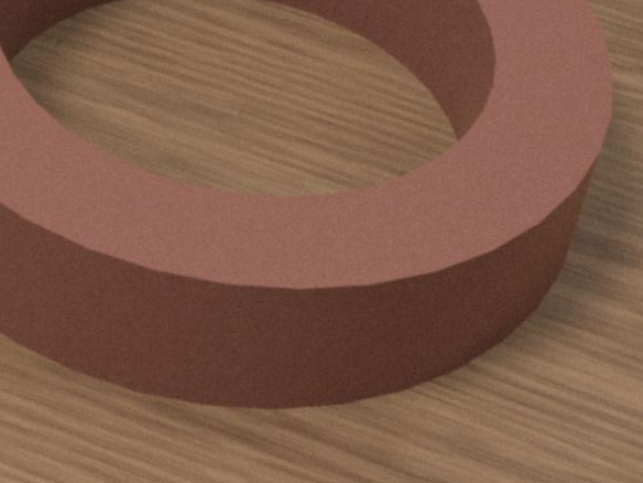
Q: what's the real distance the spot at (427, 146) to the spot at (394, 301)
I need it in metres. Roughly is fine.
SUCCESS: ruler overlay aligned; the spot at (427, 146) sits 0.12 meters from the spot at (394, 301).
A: 0.12 meters
